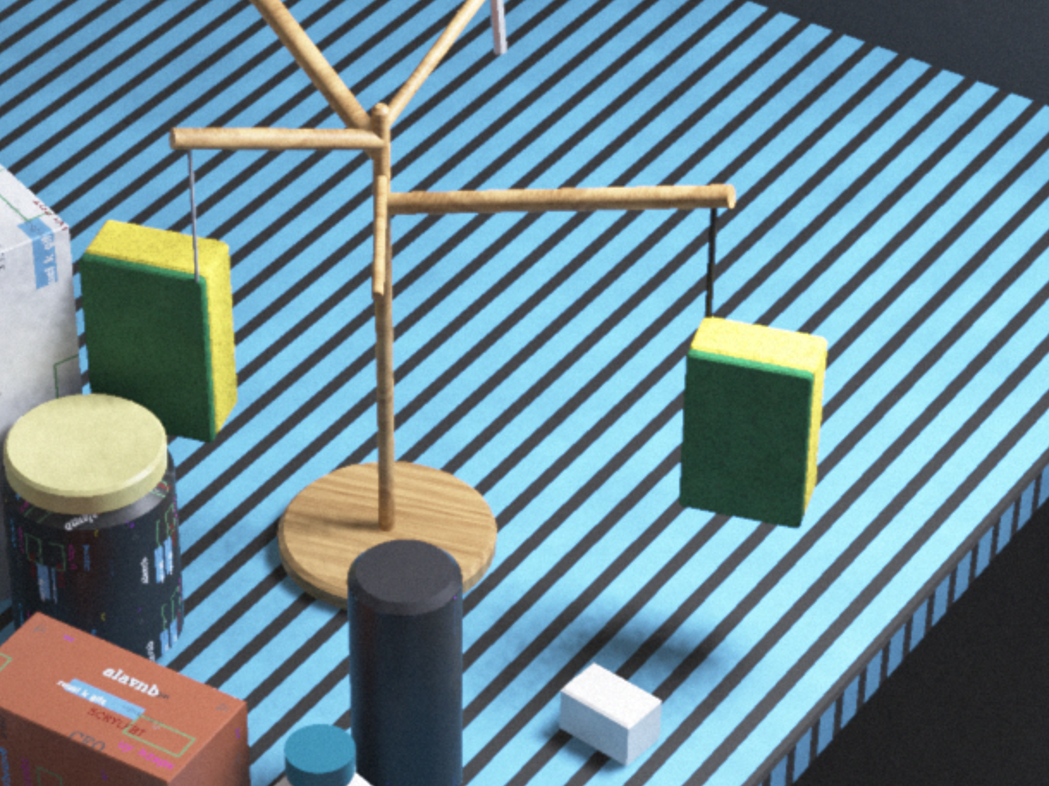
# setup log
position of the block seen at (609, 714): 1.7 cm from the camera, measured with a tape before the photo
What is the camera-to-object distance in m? It looks closer to 1.7 m, so I'd double-check that 1.7 cm.
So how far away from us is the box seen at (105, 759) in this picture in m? Looks like 1.6 m.
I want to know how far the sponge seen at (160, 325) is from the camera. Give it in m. The depth is 1.8 m.
